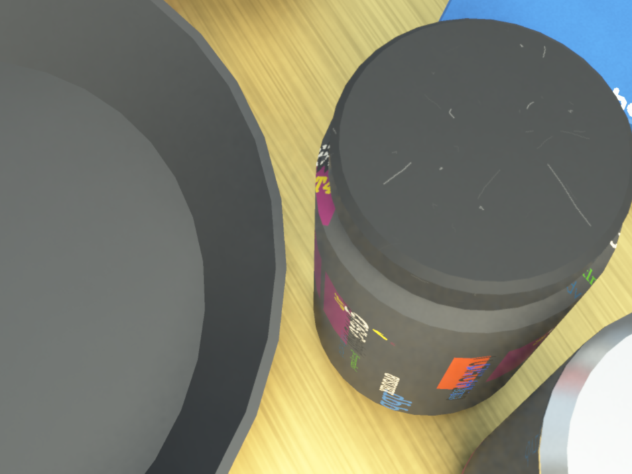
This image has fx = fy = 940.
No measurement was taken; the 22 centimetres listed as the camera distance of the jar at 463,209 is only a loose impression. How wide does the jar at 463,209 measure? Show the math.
Distance from the camera ≈ 20.9 cm
Opposite edges: (316, 167), (604, 270)
Size in pixels = √((604 − 316)² + (270 − 167)²) = 306 px
Physical size = distance from the camera × size in pixels / focal length = 20.9 × 306 / 940 = 6.8 cm
